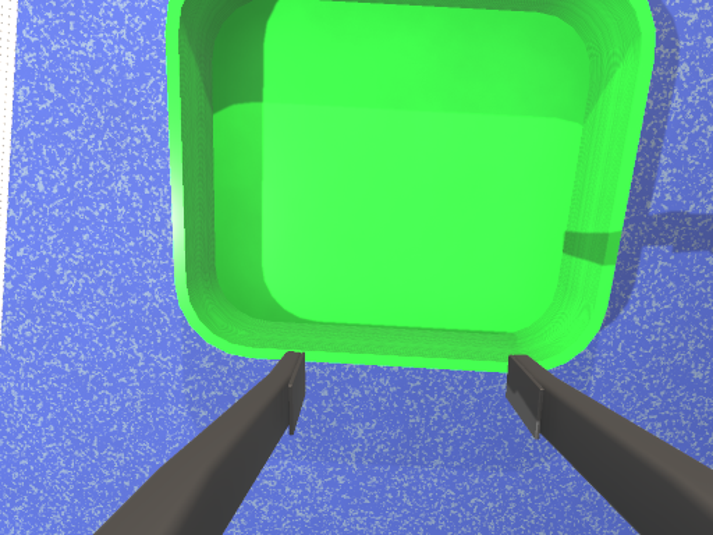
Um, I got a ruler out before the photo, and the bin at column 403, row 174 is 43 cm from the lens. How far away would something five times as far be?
215 cm
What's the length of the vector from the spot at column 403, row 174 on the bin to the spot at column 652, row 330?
Around 34 cm
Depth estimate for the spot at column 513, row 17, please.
Around 40 cm
